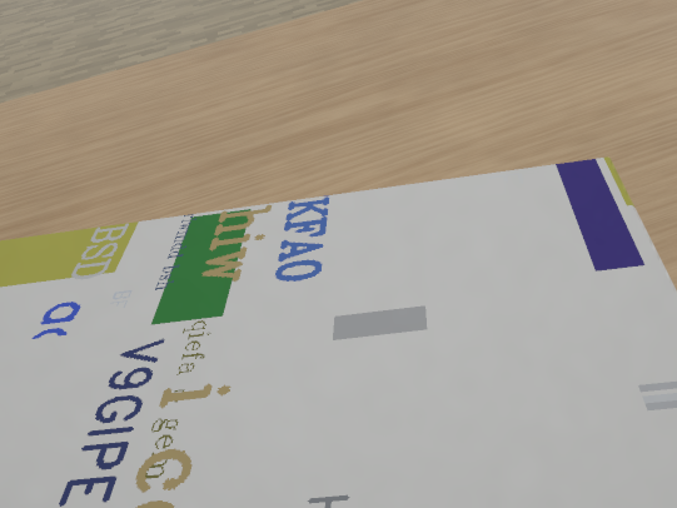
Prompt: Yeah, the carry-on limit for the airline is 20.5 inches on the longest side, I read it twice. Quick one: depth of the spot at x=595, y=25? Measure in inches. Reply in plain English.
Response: Seen from the camera, the spot at x=595, y=25 lies at a depth of 15.7 inches.

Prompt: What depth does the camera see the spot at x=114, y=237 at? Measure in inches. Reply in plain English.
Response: The distance from the camera to the spot at x=114, y=237 is 8.4 inches.

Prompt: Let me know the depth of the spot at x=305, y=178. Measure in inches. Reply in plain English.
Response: The distance between the lens and the spot at x=305, y=178 is 12.7 inches.

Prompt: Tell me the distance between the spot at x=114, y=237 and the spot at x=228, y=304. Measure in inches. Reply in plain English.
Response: The direct distance between the spot at x=114, y=237 and the spot at x=228, y=304 works out to 2.1 inches.

